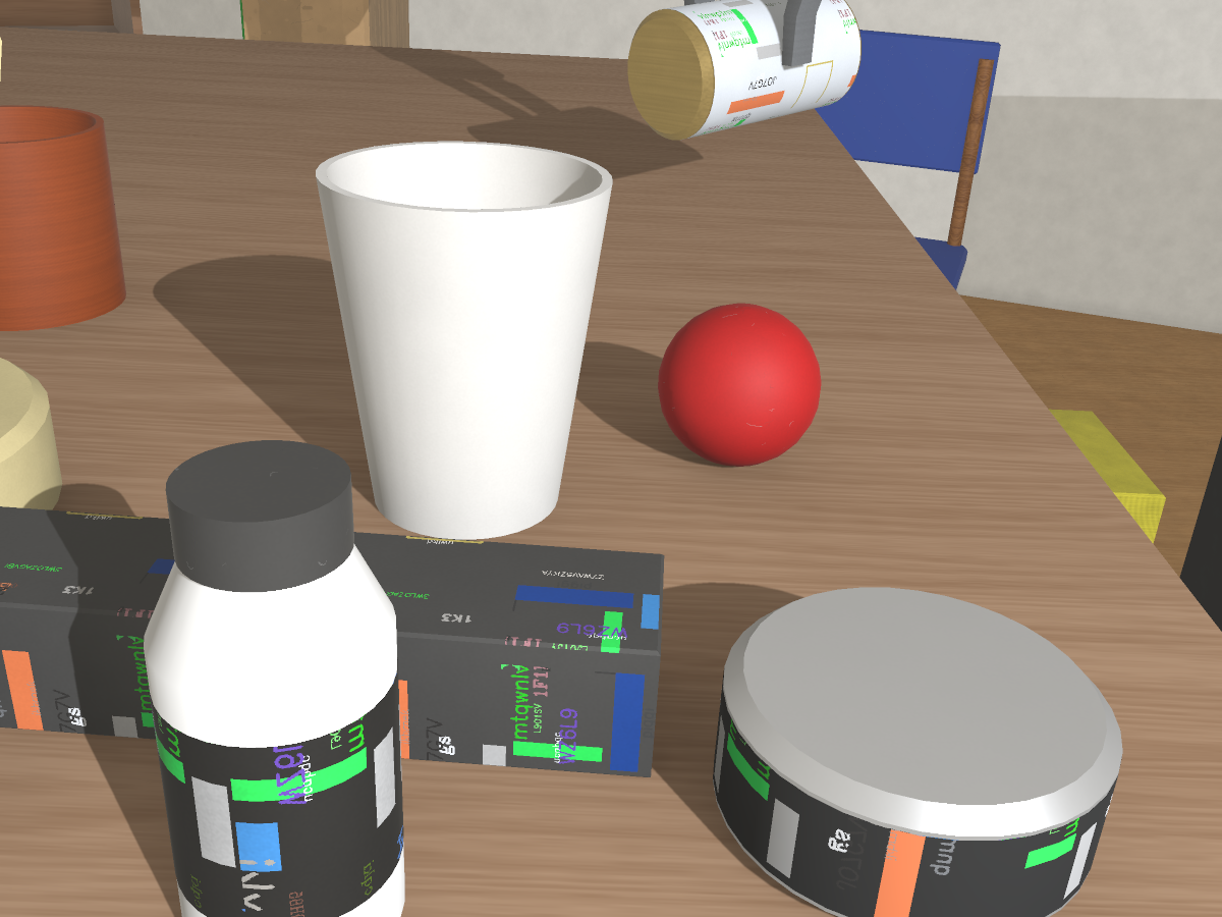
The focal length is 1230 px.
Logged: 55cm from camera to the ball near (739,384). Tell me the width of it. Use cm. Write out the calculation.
Depth ≈ 55.0 cm (from the question)
Endpoints: (658, 385), (820, 385)
Size in the image = 820 - 658 = 162 px
Physical size = depth · size in the image / focal length = 55.0 · 162 / 1230 = 7.2 cm
